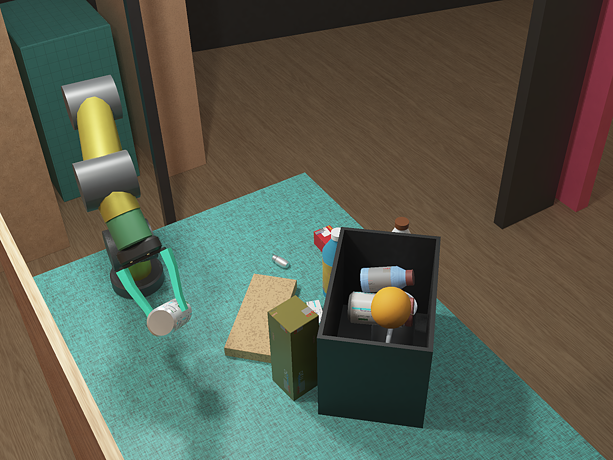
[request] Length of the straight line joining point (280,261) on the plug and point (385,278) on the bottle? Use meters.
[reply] 0.38 m
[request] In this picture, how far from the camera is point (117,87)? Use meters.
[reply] 3.21 m
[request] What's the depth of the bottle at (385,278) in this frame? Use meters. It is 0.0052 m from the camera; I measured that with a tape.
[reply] I think there's been a mix-up: it looks like 1.47 m, not 0.0052 m.
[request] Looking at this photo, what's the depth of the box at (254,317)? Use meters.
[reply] 1.64 m
